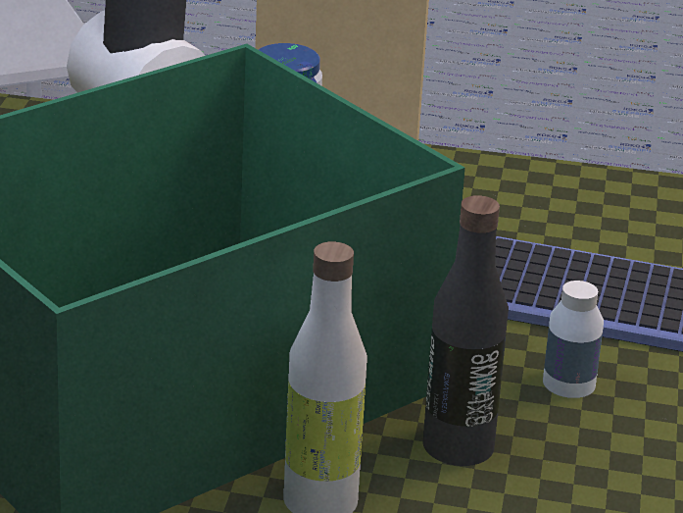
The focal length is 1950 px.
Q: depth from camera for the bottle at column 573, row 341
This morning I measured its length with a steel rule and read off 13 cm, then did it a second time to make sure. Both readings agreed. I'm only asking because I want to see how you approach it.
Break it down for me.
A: Real size = 13.0 cm (given)
Edge pixels: (567, 396), (581, 281)
Apparent size = sqrt((581 - 567)^2 + (396 - 281)^2) = 116 px
Depth = focal length * real size / apparent size = 1950 * 13.0 / 116 = 218.5 cm
